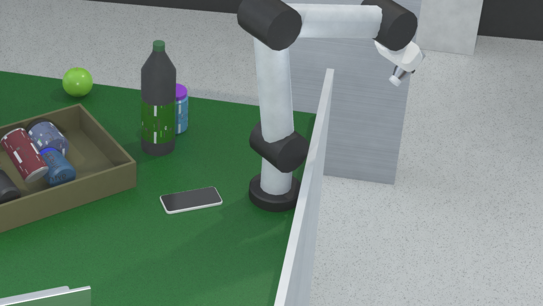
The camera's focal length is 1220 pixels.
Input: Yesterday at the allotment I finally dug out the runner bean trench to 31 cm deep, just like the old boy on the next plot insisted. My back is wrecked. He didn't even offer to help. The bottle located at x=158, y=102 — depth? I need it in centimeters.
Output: about 304 cm
